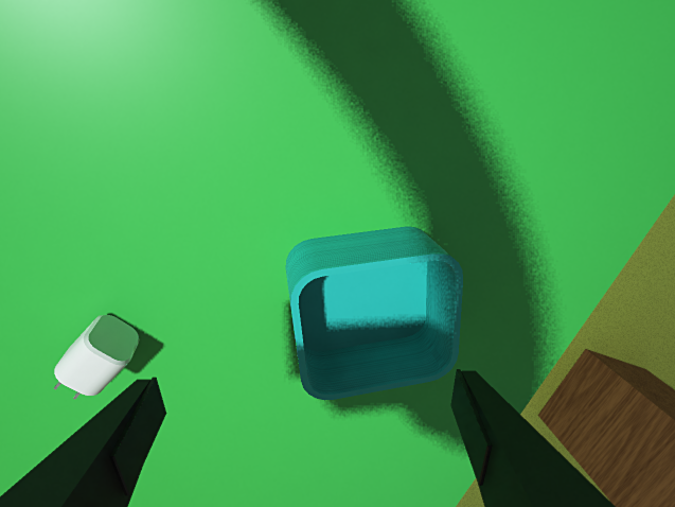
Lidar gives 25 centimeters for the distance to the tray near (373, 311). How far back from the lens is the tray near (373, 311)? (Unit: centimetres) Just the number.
25
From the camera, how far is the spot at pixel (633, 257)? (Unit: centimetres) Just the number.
131.1
